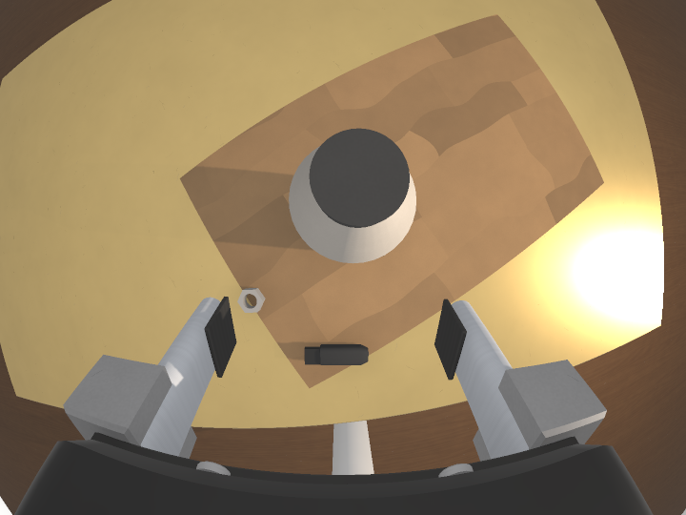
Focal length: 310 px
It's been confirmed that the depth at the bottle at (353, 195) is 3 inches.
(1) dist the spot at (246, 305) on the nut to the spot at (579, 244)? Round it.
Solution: Roughly 11 inches
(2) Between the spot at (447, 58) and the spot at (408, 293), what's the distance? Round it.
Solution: Roughly 8 inches
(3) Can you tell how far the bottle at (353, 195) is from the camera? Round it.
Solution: 3 inches
